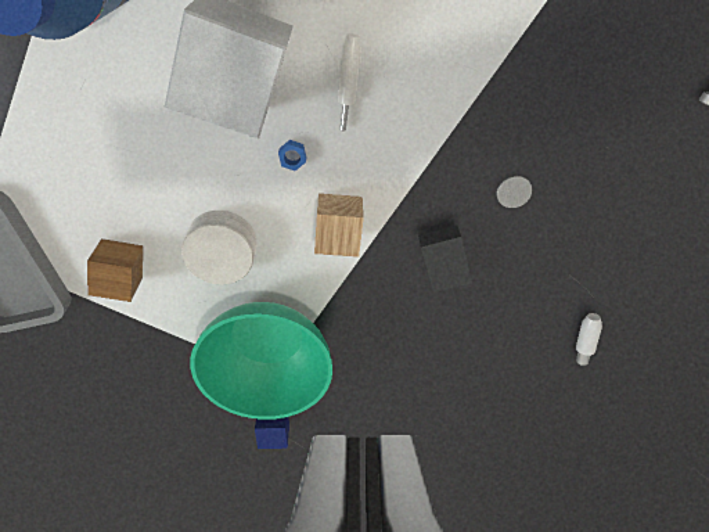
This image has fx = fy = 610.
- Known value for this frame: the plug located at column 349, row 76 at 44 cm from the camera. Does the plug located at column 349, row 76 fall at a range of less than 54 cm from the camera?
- Yes.
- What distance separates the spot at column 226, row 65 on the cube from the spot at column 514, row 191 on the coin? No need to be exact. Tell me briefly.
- I get 25 cm.
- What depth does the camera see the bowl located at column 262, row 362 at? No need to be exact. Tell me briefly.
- It's 60 cm away.
